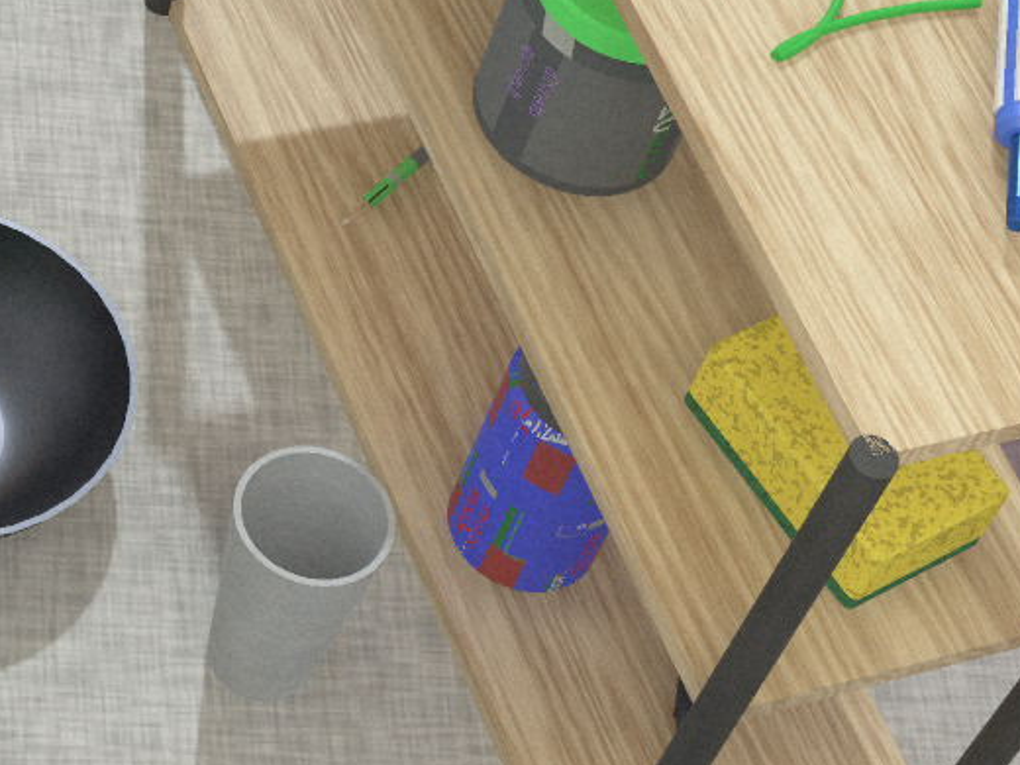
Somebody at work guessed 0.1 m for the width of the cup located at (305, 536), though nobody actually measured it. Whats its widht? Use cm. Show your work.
Distance from the camera ≈ 135.1 cm
Opposite edges: (222, 561), (365, 588)
Span in the image = sqrt((365 - 222)^2 + (588 - 561)^2) = 146 px
Focal length ≈ 3380 px
Physical span = distance from the camera * span in the image / focal length = 135.1 * 146 / 3380 = 5.8 cm
